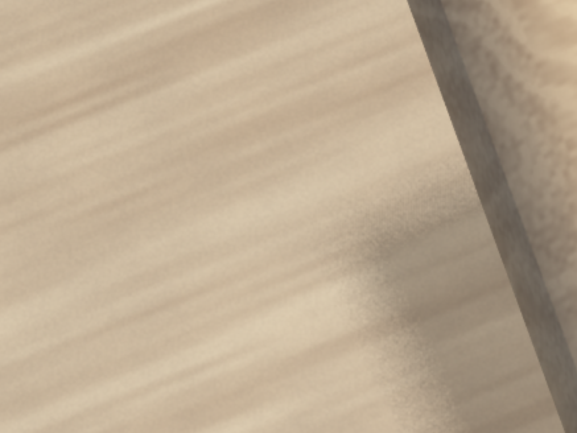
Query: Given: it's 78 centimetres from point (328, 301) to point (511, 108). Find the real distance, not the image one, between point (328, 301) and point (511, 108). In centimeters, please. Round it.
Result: 78 centimetres
